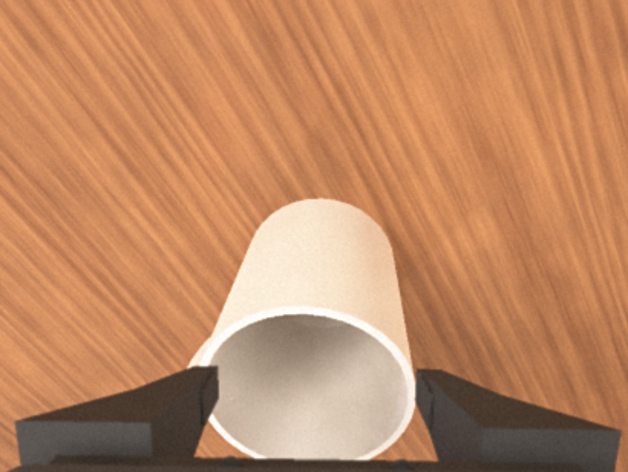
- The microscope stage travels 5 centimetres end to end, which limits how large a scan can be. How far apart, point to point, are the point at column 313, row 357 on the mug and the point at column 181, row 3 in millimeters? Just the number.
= 194
